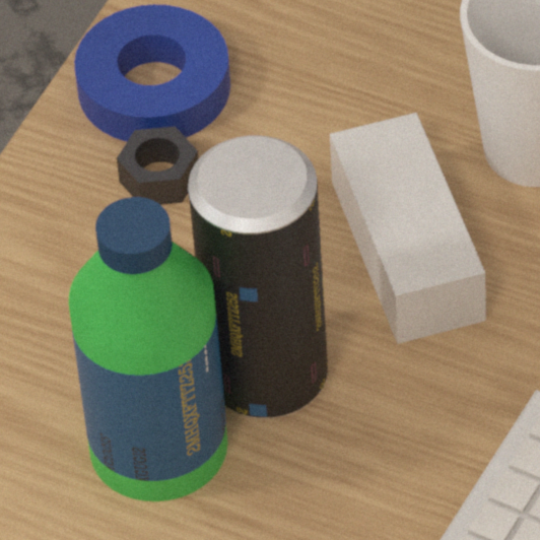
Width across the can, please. 0.05 m
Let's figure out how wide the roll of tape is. 0.07 m
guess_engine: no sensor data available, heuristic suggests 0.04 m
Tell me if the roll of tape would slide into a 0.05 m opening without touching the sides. nope
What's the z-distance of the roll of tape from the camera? 1.74 m
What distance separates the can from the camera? 1.53 m
